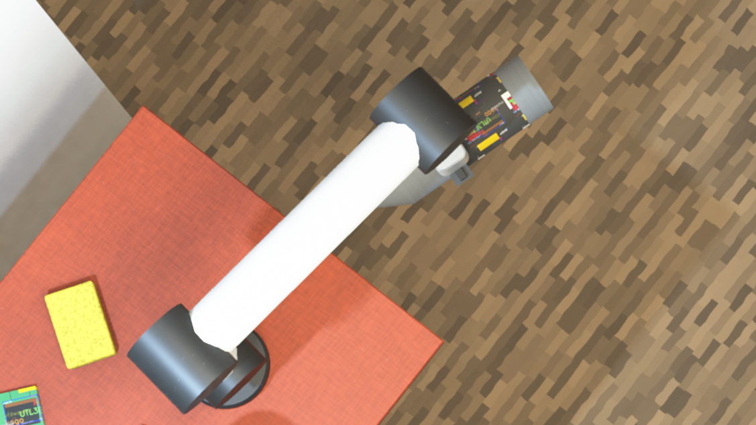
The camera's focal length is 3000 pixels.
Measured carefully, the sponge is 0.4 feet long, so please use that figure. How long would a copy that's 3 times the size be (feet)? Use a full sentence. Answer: It works out to 1.2 feet.
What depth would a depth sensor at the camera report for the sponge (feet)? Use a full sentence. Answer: The camera sees the sponge at a depth of 15.4 feet.
